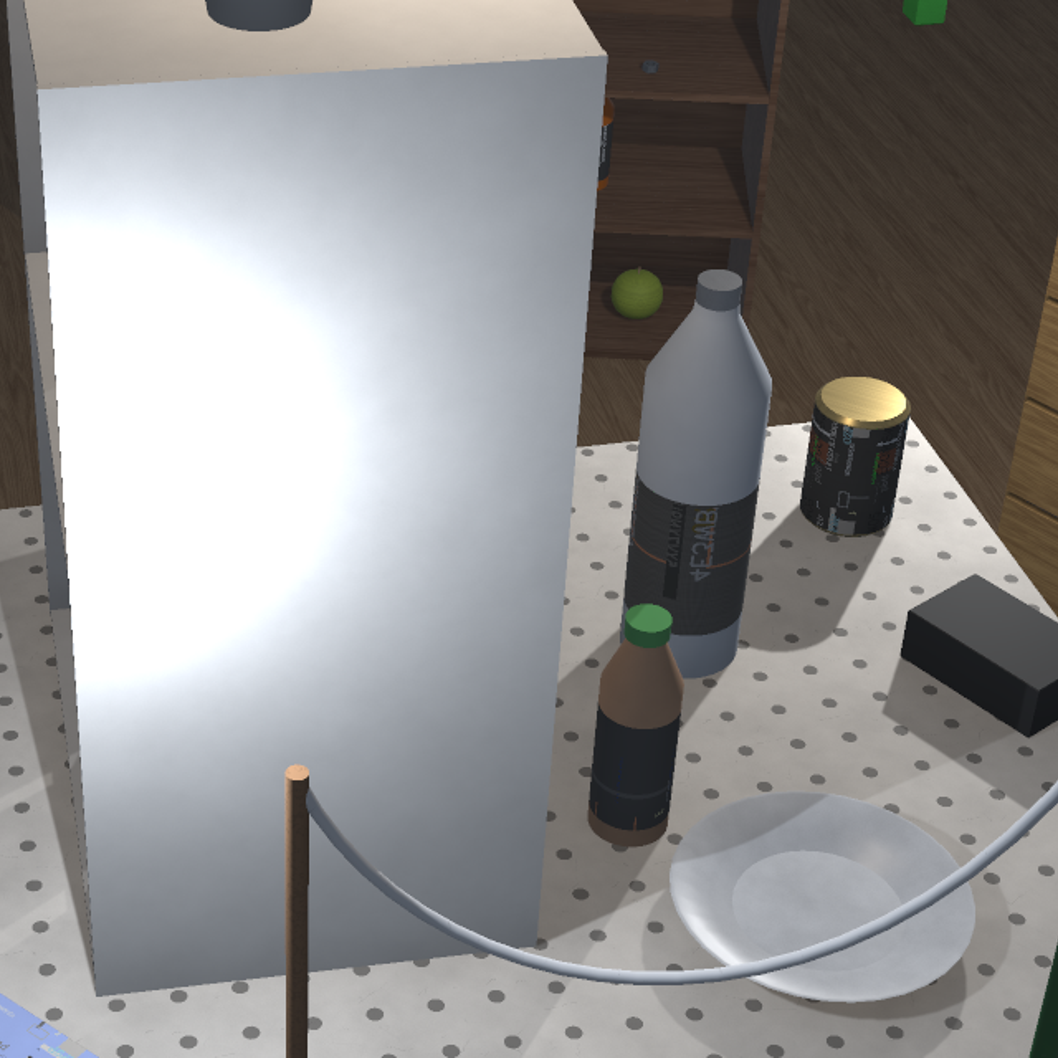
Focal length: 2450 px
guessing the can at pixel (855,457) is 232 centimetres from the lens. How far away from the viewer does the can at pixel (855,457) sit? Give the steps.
Actual span ≈ 7.1 cm
Opposite edges: (808, 449), (899, 464)
Span in pixels = √((899 − 808)² + (464 − 449)²) = 92 px
Distance from the camera = focal length × actual span / span in pixels = 2450 × 7.1 / 92 = 189.1 cm
